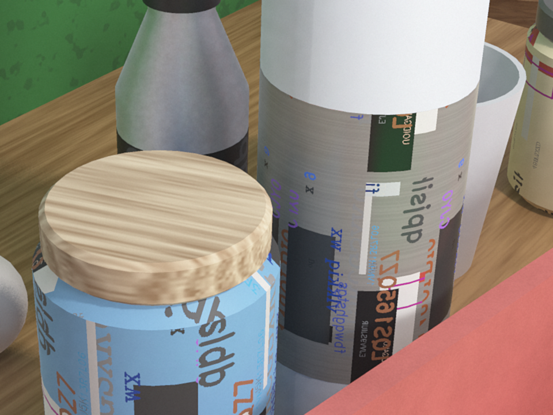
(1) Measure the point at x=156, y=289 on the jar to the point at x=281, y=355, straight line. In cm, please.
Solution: Estimated: 11.4 centimetres.
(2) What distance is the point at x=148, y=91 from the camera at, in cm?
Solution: 46.5 centimetres, roughly.
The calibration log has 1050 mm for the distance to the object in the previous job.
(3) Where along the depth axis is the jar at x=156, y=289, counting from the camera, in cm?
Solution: 35.3 centimetres, roughly.
